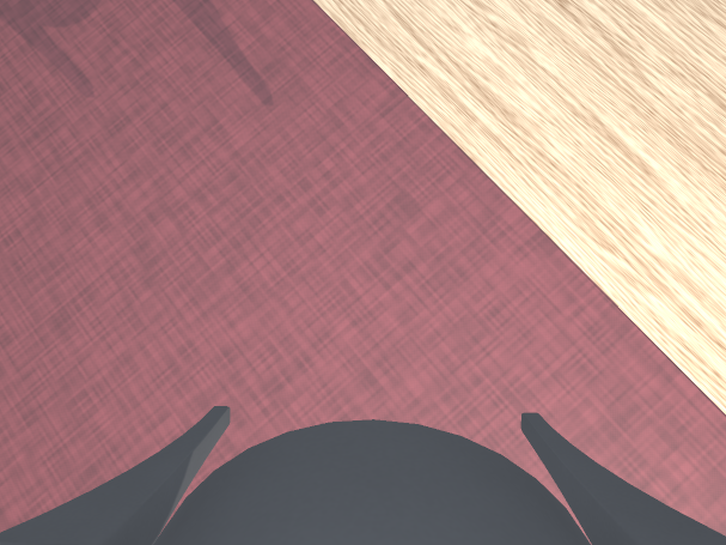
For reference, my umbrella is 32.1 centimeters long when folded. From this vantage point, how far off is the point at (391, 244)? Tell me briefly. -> The camera is 26.8 centimeters from the point at (391, 244).
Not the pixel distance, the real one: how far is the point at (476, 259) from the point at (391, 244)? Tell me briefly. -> Looks like 5.3 centimeters.
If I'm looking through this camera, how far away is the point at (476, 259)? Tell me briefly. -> The depth is 26.2 centimeters.
